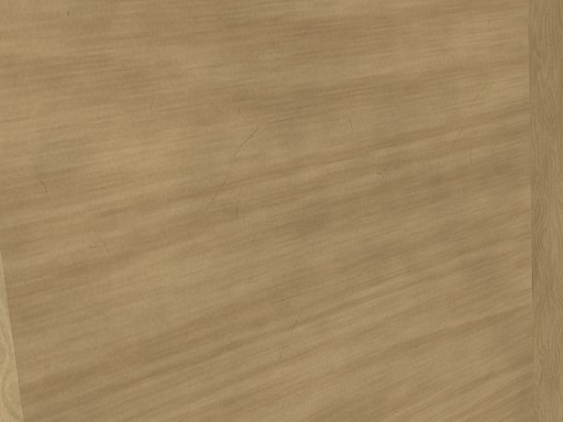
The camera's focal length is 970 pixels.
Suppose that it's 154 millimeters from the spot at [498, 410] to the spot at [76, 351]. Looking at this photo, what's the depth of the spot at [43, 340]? 192 millimeters
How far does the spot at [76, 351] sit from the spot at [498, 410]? 154 millimeters
